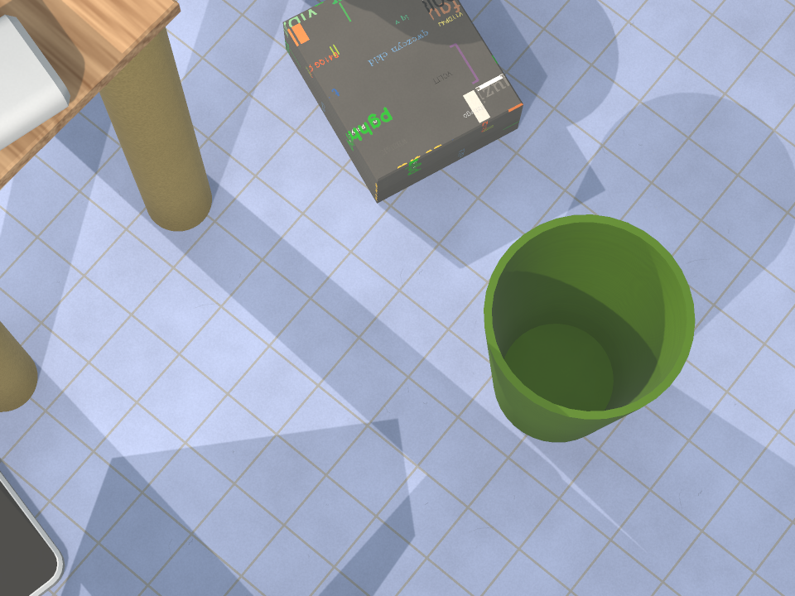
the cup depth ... 728 mm
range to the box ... 732 mm
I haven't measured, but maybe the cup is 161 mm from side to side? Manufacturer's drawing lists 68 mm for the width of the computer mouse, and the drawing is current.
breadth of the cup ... 79 mm
